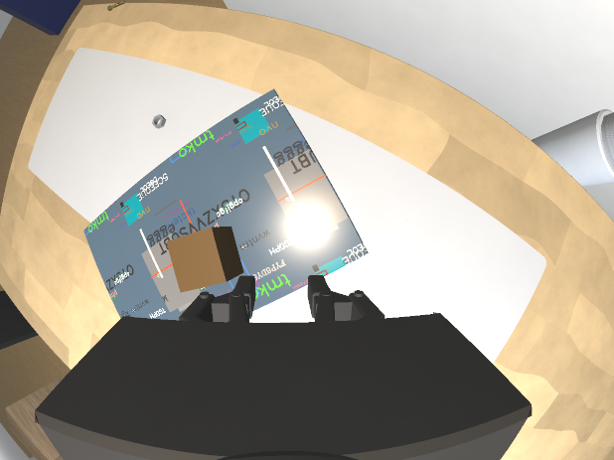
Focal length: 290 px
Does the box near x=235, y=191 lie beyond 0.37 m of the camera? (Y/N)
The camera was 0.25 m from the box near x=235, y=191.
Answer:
N
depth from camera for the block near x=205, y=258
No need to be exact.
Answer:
0.21 m
